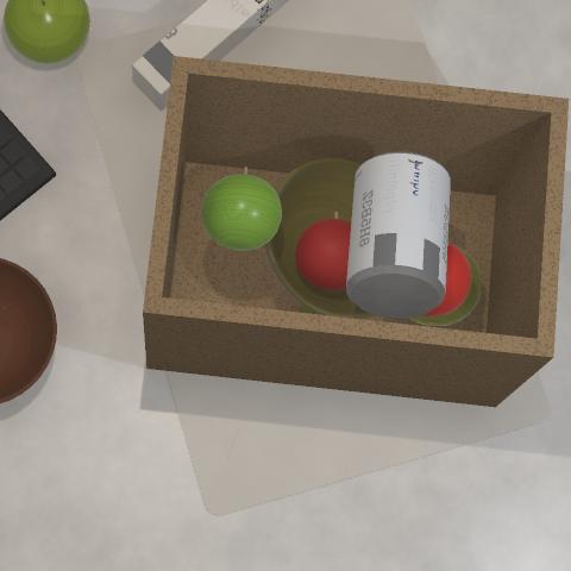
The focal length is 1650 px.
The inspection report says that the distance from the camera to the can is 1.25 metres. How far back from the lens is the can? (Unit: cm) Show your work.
Depth ≈ 125.0 cm (as stated)
Answer: 125.0 cm
